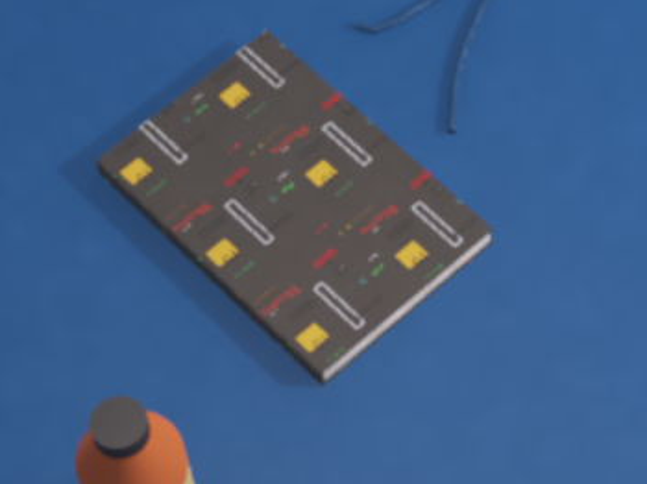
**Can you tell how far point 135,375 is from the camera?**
It's about 133 cm away.

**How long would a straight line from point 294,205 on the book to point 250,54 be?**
About 11.7 cm.

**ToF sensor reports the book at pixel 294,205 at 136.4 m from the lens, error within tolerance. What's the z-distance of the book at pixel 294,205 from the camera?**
It looks closer to 136.4 cm, so I'd double-check that 136.4 m.

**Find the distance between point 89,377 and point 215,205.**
Around 13 cm, point to point.

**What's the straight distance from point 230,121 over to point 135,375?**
Straight line: 17.7 cm.

